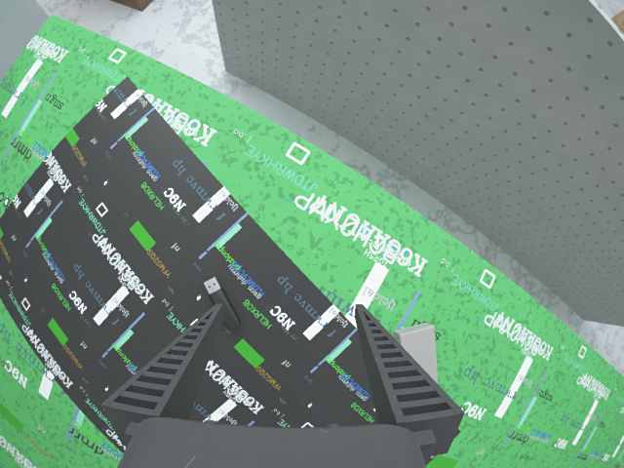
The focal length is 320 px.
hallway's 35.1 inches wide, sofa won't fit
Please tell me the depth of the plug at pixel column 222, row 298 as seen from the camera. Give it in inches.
10.9 inches

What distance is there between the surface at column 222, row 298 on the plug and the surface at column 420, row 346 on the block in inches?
7.6 inches

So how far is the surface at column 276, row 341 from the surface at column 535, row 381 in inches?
13.8 inches

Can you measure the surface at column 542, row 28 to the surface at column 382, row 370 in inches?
19.4 inches

